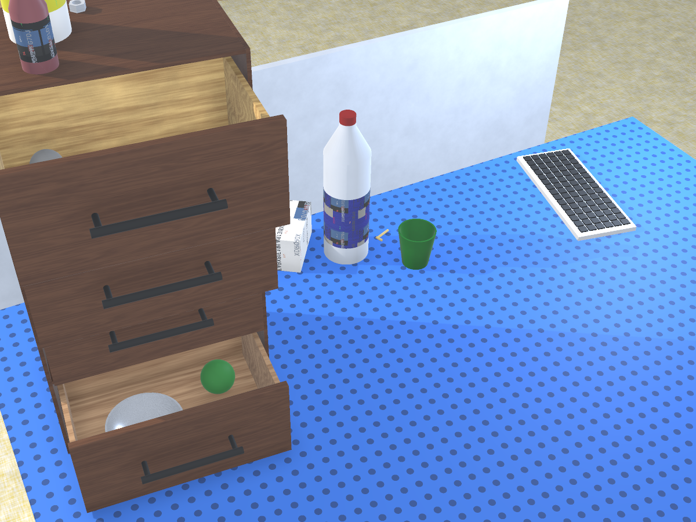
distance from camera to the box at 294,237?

1.737 meters

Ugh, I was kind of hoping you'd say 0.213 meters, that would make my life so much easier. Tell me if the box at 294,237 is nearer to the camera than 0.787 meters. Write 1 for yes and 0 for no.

0

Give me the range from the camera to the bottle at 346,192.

1.687 meters

